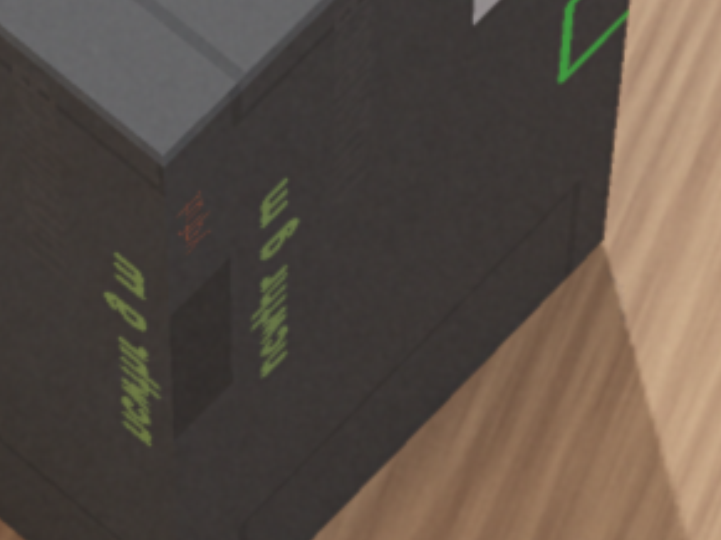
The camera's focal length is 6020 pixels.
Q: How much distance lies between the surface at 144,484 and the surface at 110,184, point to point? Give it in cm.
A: Somewhere around 8.6 centimetres.
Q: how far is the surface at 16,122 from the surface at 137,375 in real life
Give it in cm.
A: 5.1 centimetres or so.
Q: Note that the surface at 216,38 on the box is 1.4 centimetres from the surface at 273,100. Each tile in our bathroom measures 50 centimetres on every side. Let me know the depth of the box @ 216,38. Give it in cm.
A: Depth: 74.2 centimetres.
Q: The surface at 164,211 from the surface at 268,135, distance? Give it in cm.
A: It comes to 2 centimetres.
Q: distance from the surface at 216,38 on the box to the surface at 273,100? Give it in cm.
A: It comes to 1.4 centimetres.
